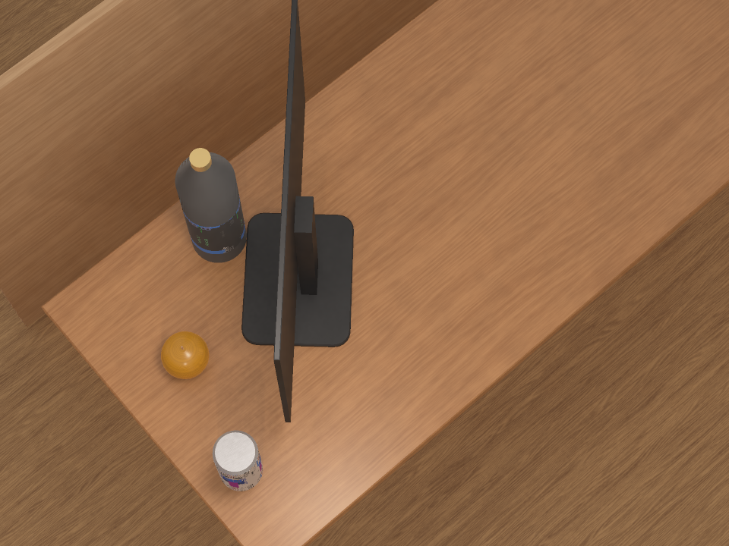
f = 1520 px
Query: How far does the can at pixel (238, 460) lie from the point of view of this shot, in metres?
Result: 2.19 m
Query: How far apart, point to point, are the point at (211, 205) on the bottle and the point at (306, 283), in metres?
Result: 0.22 m
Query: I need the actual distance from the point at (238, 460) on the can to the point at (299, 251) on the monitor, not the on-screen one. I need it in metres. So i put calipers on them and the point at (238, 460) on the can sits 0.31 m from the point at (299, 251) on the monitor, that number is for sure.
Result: 0.31 m
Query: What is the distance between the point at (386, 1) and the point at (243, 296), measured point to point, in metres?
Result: 1.02 m
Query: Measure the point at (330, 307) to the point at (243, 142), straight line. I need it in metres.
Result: 0.92 m
